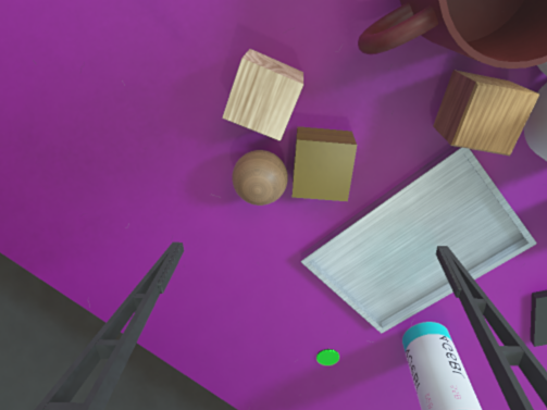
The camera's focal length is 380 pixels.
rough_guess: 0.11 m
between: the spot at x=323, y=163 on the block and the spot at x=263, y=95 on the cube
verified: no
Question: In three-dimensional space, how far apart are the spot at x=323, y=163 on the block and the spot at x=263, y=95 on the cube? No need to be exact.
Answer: 0.06 m

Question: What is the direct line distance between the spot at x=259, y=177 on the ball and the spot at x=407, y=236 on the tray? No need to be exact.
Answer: 0.14 m

